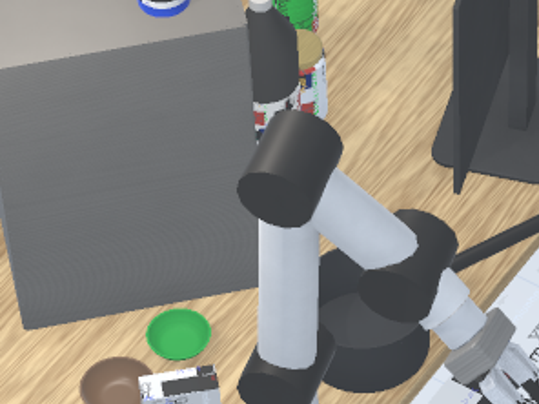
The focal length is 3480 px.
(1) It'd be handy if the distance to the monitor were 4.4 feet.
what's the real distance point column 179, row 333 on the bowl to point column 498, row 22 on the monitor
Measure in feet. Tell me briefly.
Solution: About 1.9 feet apart.
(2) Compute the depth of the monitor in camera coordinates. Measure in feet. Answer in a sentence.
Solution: I'd say 14.5 feet.
